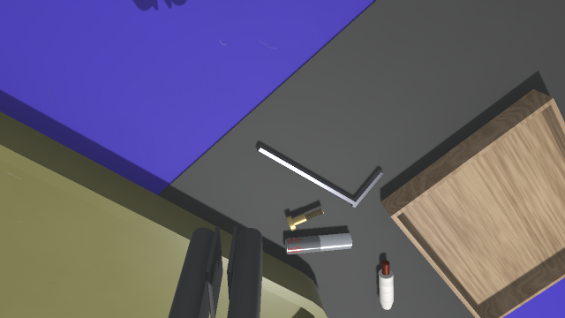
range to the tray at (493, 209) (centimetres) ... 31
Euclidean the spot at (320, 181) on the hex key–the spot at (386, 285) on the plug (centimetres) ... 10
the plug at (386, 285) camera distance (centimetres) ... 32
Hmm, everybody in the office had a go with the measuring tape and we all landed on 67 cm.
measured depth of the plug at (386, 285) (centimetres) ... 67
